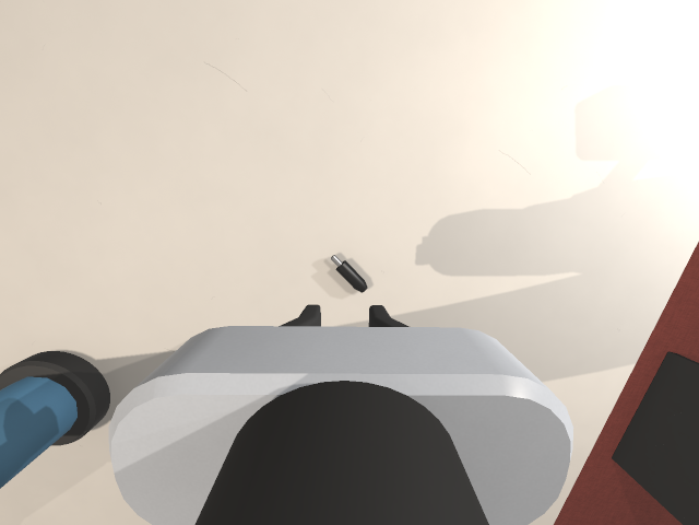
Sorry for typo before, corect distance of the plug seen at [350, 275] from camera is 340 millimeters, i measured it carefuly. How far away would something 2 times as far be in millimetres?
680 millimeters
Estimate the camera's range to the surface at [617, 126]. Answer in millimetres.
333 millimeters
